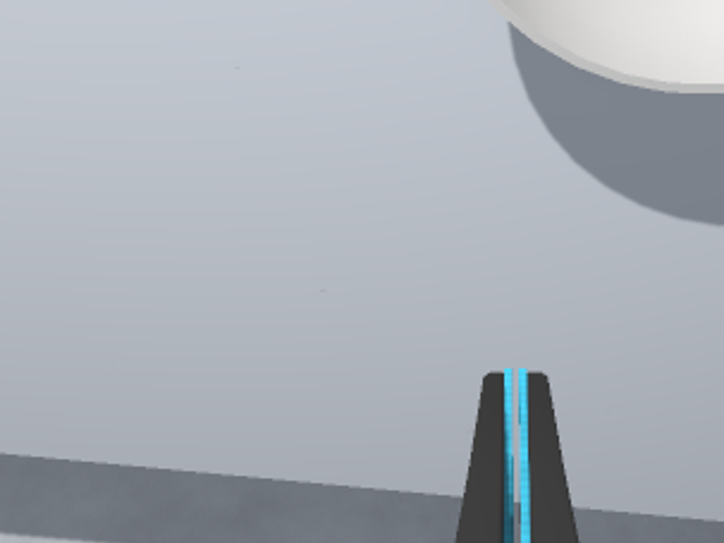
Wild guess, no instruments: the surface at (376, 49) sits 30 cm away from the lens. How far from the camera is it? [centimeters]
33 cm.
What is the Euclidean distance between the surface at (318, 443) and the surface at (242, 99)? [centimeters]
17 cm.
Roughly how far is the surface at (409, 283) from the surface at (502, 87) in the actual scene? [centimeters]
9 cm.
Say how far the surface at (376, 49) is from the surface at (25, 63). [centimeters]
12 cm.
